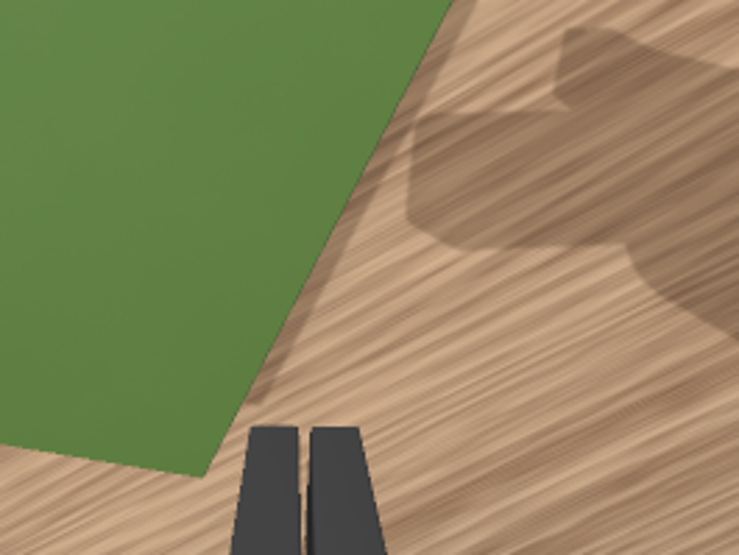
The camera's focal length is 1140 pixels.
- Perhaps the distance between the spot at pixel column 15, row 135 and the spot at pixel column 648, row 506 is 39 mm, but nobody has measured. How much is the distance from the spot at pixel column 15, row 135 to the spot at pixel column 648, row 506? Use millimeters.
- About 249 mm
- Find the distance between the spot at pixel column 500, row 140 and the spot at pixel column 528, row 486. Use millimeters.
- About 129 mm
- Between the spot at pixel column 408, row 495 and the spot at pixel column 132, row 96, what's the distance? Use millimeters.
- About 181 mm
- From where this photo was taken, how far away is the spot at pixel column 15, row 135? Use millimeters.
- About 205 mm
